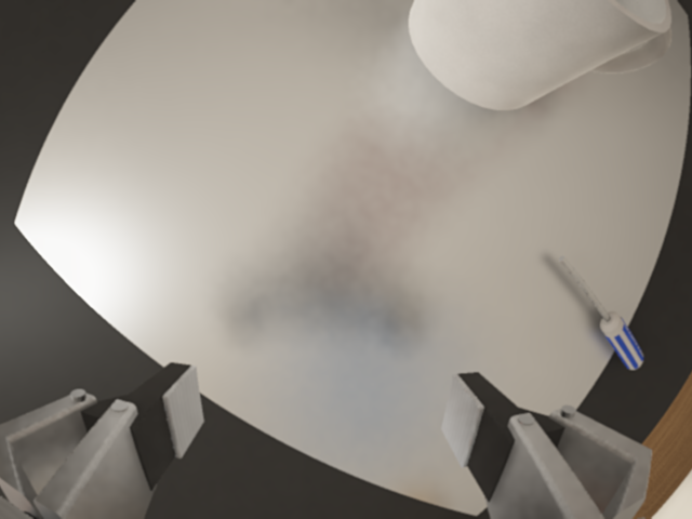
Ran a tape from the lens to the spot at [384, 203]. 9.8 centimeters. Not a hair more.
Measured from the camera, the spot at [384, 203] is 9.8 centimeters away.
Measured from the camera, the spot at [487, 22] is 5.7 centimeters away.
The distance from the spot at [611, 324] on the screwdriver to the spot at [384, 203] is 11.2 centimeters.
